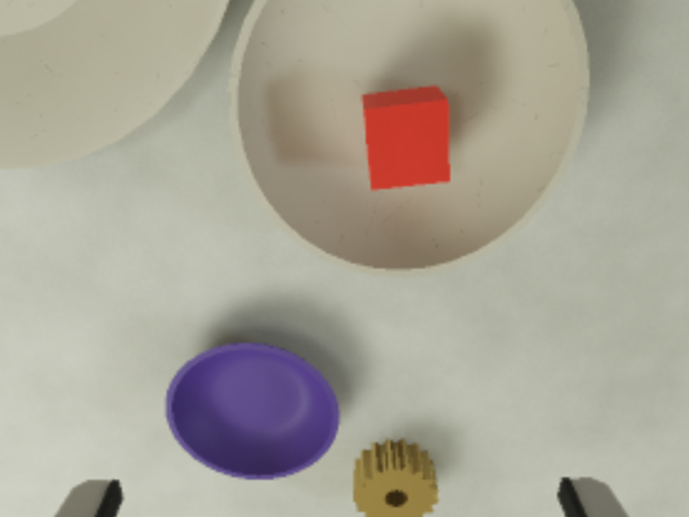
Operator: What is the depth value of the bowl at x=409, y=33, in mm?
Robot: Approximately 209 mm.
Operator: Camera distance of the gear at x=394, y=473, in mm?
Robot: 271 mm from the camera.
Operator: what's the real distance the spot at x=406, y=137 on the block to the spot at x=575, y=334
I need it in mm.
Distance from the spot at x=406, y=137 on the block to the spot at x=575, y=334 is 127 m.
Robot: About 127 mm, going by the photo. Is 127 m a typo?
